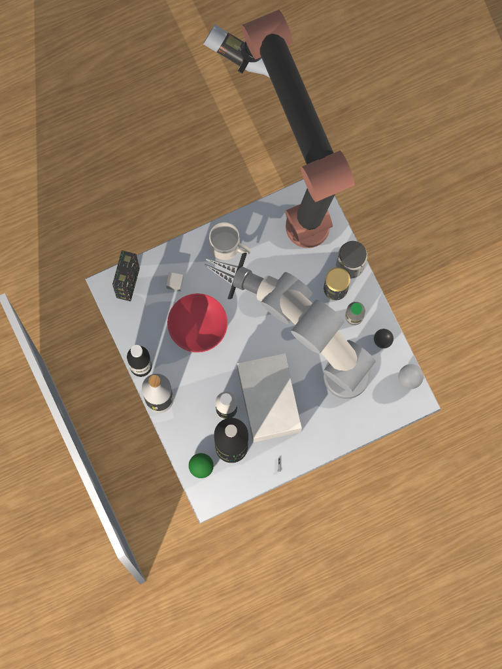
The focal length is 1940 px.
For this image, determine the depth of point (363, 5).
6.37 m

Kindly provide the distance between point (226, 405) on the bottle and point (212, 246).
0.45 m

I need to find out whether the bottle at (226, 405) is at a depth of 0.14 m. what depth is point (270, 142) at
6.28 m

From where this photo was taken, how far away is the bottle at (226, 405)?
5.03 m

